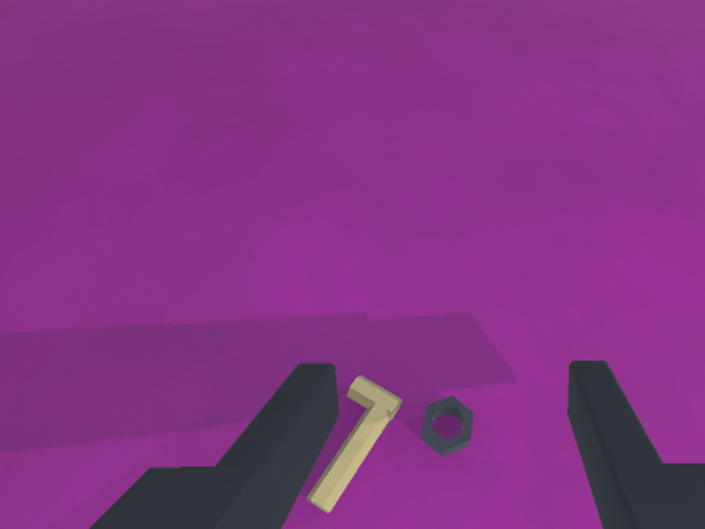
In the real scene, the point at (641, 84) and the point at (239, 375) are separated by 26.9 cm, point to point.
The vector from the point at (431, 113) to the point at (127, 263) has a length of 15.3 cm.
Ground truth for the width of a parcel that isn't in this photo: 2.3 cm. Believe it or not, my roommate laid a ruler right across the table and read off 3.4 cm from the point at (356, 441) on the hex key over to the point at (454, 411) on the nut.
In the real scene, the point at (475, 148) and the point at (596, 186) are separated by 6.5 cm, point to point.
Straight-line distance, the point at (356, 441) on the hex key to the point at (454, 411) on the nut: 3.4 cm.
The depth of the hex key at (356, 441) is 16.9 cm.
